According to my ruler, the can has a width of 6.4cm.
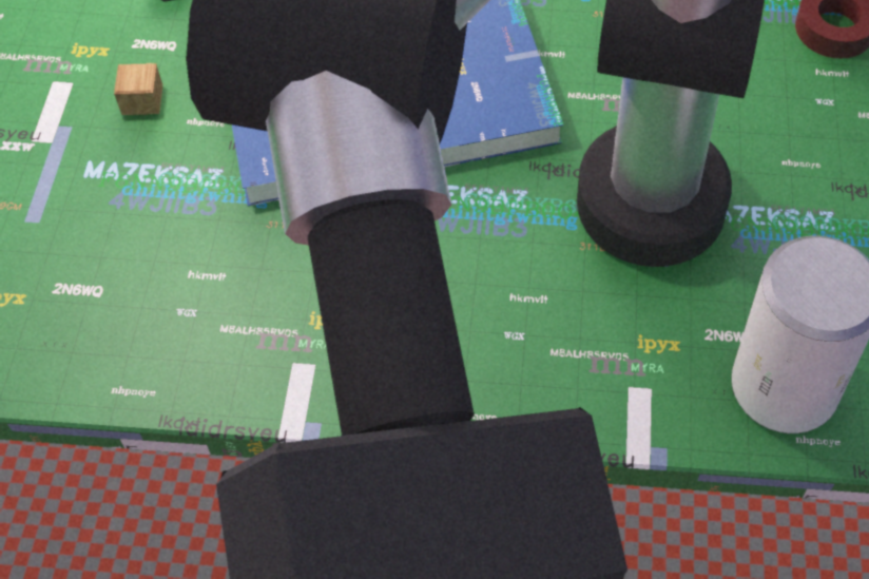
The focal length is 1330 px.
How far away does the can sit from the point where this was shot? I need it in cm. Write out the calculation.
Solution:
Physical size = 6.4 cm (as stated)
Edge pixels: (751, 309), (859, 360)
Apparent size = √((859 − 751)² + (360 − 309)²) = 119 px
Distance from the camera = focal length × physical size ÷ apparent size = 1330 × 6.4 ÷ 119 = 71.5 cm
